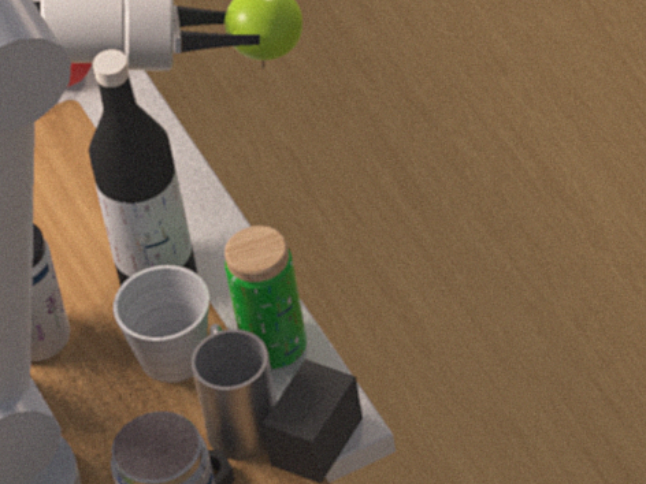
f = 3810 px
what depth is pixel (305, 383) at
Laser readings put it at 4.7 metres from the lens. 4.7 metres
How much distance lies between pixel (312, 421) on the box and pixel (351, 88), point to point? 1.92 metres
